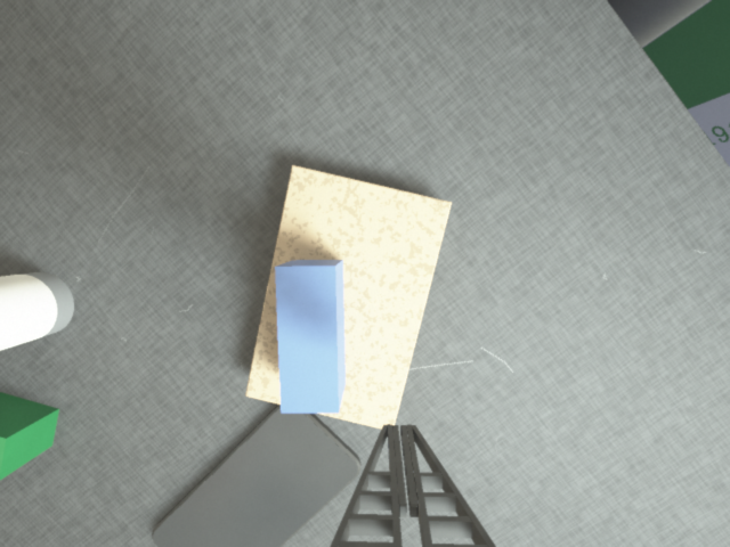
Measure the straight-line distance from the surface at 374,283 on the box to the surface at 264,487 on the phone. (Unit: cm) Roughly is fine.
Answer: 17
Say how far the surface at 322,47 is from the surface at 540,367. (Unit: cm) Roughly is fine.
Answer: 26
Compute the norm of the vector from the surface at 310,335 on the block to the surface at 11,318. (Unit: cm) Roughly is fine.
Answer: 18
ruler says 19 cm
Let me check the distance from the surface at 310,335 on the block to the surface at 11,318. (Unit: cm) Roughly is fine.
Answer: 19
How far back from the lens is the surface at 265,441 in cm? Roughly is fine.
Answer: 28
